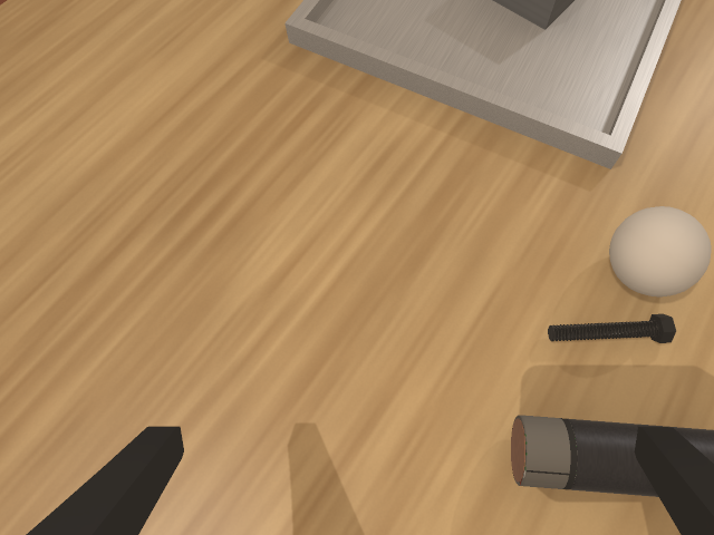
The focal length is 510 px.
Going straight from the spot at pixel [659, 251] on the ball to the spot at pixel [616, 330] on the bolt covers 31 mm.
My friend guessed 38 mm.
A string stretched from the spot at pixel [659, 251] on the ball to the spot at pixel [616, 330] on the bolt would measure 31 mm.
